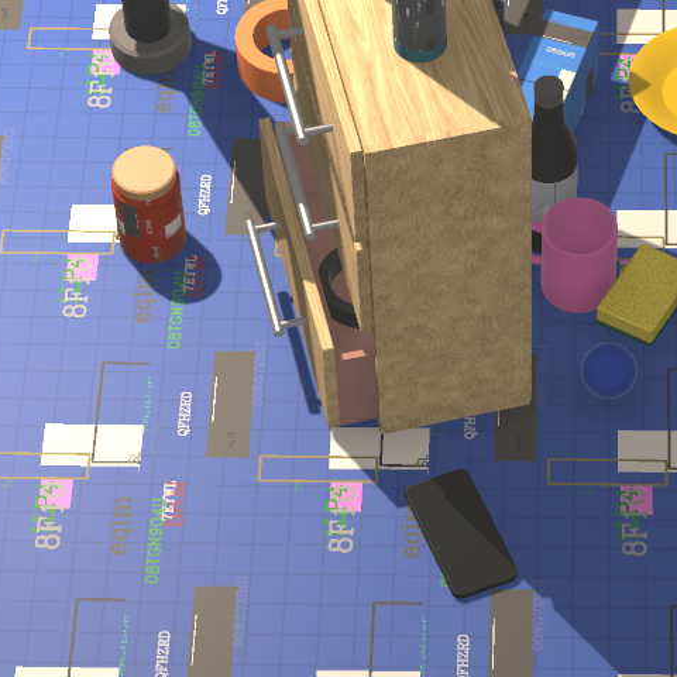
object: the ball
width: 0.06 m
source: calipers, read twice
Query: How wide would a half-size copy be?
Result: 0.03 m.
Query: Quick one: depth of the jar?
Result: 3.91 m.
